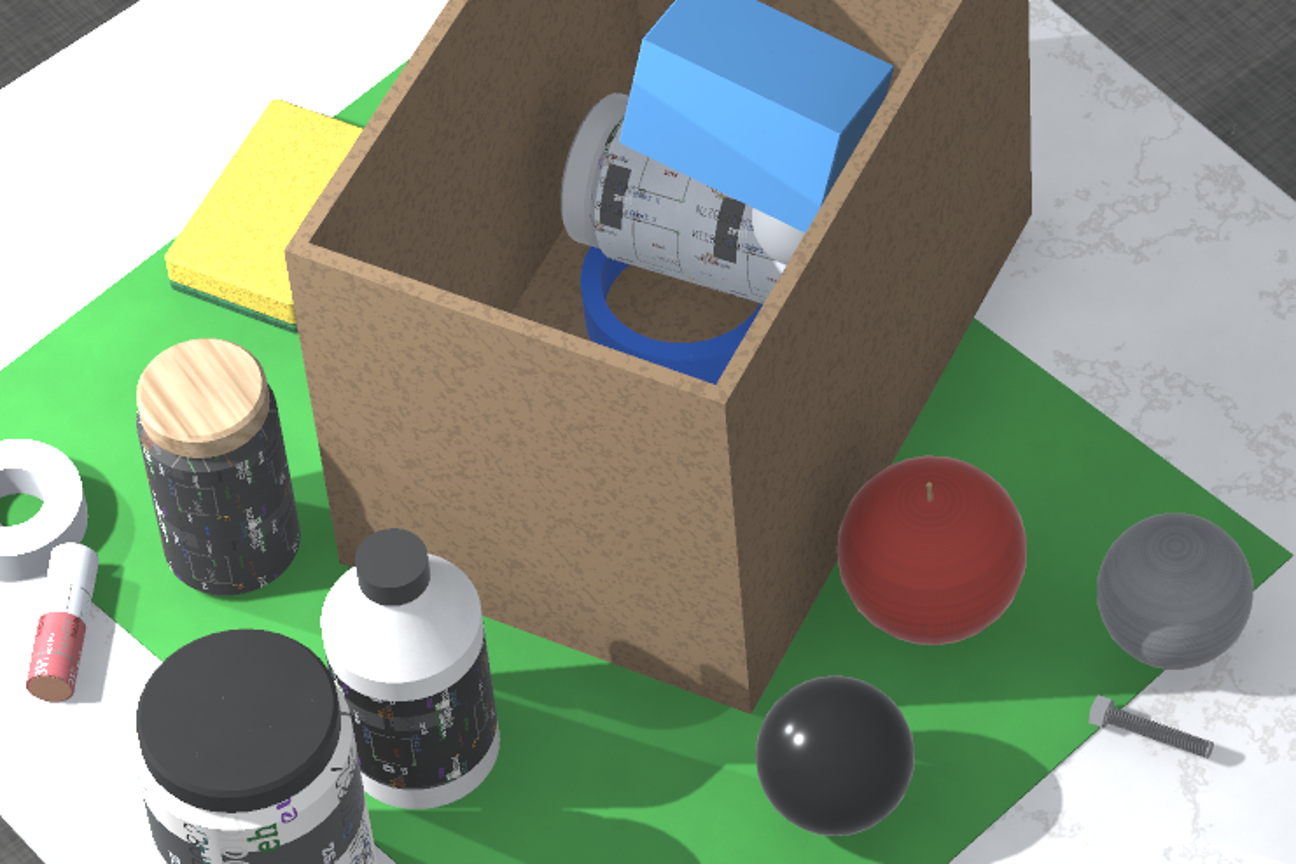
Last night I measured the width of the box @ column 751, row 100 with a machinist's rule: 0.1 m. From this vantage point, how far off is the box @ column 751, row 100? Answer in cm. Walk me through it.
Physical span: about 10.0 cm, as given
Opposite edges: (640, 48), (852, 151)
Span in pixels = sqrt((852 - 640)^2 + (151 - 48)^2) = 236 px
Focal length: about 5720 px
Distance from the camera = focal length * physical span / span in pixels = 5720 * 10.0 / 236 = 242.4 cm
